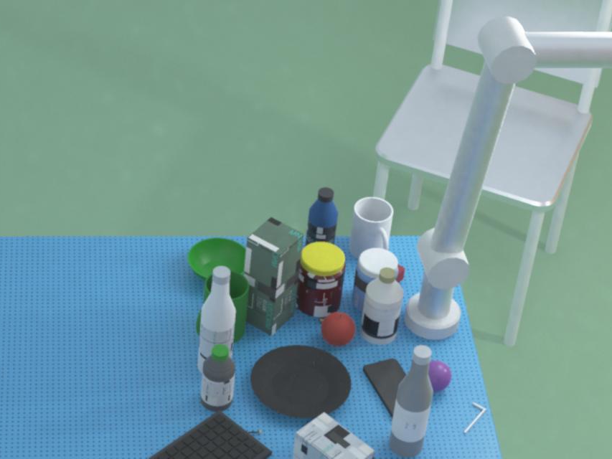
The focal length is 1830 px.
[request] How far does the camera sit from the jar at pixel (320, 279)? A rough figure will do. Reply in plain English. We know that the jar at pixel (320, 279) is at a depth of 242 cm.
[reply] 242 cm.
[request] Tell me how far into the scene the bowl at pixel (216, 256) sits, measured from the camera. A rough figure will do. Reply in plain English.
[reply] Depth: 253 cm.
